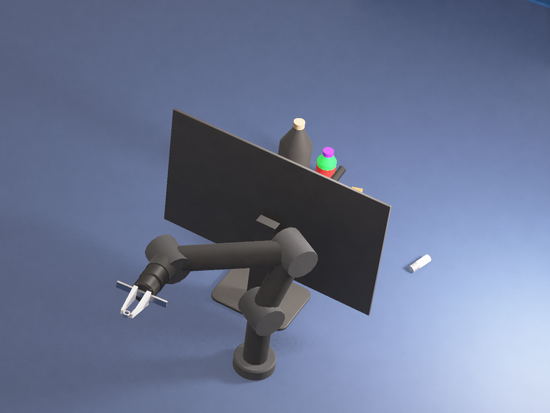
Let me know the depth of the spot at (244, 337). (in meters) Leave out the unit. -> 4.41
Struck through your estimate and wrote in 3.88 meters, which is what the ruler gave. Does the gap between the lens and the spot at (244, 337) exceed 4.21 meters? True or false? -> false
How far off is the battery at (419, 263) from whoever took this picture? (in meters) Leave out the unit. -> 4.2
